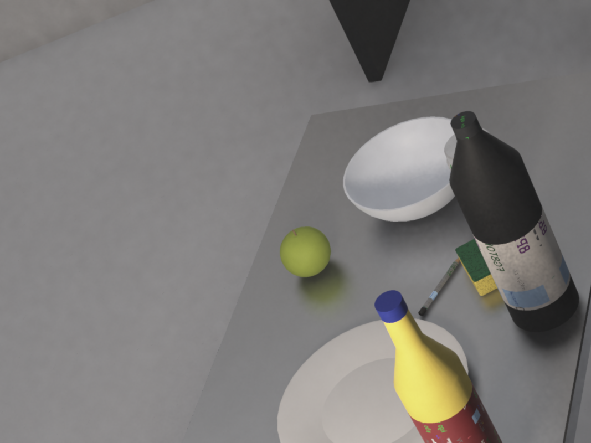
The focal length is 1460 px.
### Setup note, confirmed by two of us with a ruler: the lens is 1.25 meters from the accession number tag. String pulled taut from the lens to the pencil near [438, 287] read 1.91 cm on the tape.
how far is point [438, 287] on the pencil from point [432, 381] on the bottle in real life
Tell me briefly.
About 0.41 meters.

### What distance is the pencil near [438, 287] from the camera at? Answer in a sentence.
1.91 cm can't be right. It looks like about 1.91 meters.

